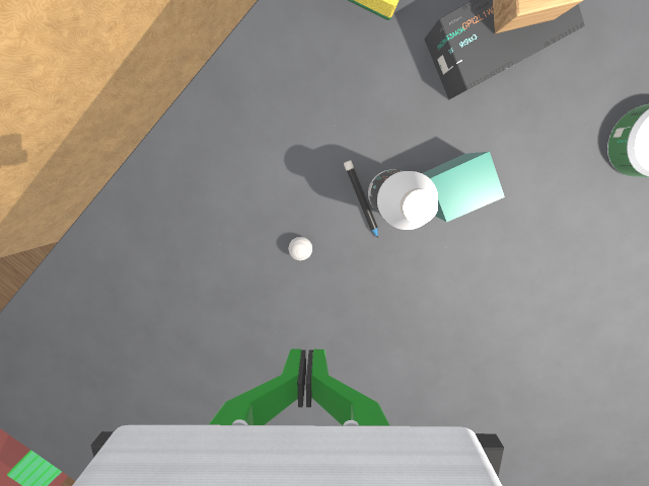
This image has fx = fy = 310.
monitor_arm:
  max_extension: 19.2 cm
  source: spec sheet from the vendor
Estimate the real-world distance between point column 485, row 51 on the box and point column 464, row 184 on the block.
13.4 cm
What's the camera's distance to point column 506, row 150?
39.2 cm
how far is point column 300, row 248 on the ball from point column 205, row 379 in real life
27 cm
